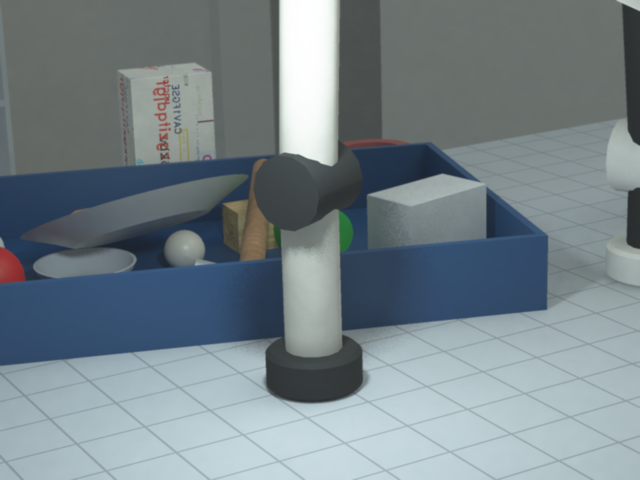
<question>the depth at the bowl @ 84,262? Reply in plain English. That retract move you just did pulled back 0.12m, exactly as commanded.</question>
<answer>Close to 1.62m.</answer>
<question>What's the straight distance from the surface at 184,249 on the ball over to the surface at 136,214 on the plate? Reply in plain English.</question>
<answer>I'd say 0.09m.</answer>
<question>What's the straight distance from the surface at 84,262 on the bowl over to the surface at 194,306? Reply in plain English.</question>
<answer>Roughly 0.25m in a straight line.</answer>
